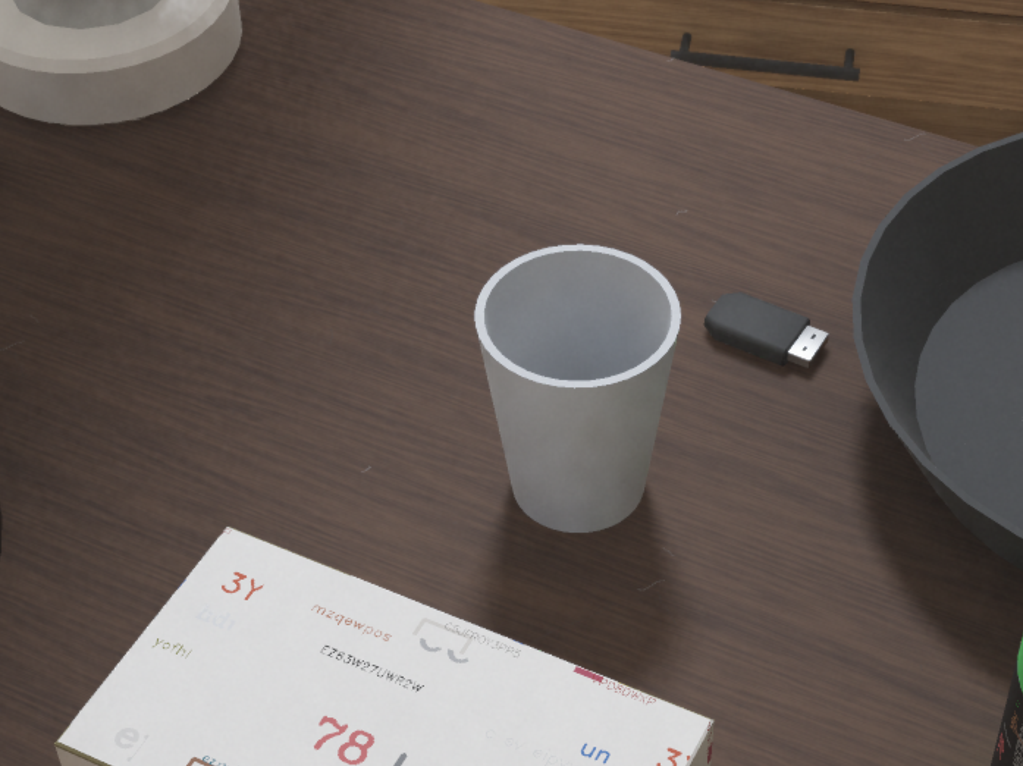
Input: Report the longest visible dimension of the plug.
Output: about 45 mm
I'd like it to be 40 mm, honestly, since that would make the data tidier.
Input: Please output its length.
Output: about 45 mm
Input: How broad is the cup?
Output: about 61 mm
